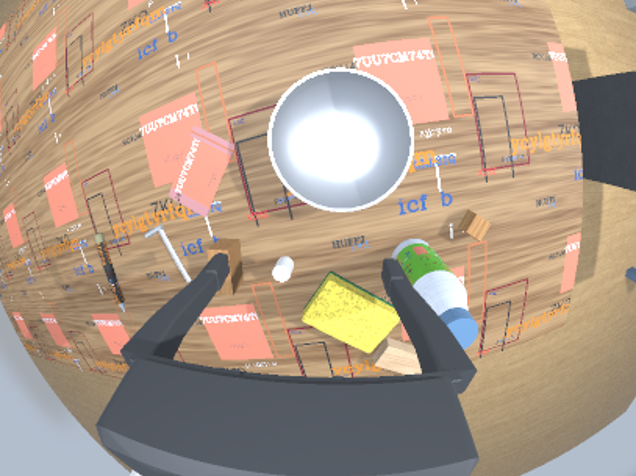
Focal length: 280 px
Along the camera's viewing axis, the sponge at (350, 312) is 28.1 centimetres out.
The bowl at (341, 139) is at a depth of 24.9 centimetres.
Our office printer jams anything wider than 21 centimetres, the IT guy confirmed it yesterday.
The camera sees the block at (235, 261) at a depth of 27.9 centimetres.
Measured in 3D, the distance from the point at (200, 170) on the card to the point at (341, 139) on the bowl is 14.9 centimetres.
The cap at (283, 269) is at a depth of 27.2 centimetres.
